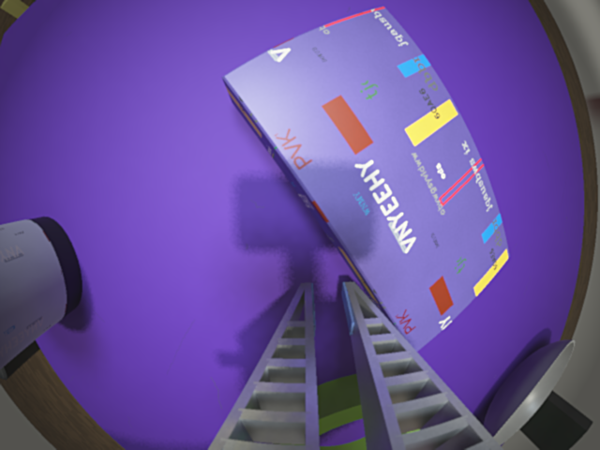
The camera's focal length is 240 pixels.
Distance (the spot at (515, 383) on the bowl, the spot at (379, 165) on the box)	273 millimeters
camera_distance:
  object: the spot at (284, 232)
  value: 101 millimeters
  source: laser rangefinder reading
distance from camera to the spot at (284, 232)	101 millimeters
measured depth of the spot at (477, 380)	147 millimeters
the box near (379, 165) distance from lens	75 millimeters
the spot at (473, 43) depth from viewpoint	99 millimeters
